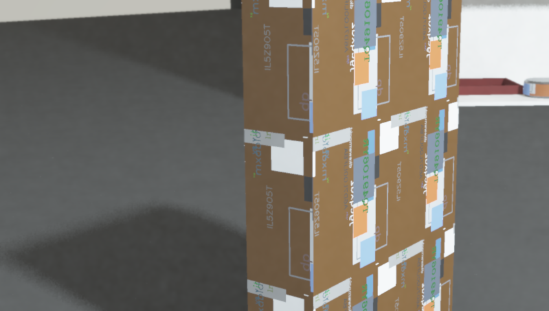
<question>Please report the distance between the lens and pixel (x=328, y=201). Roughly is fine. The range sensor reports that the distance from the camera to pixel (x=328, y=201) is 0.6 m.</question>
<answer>0.6 m</answer>
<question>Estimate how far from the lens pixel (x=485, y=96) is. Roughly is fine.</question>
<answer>2.05 m</answer>
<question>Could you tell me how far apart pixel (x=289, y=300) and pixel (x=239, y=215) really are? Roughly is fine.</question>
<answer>0.52 m</answer>
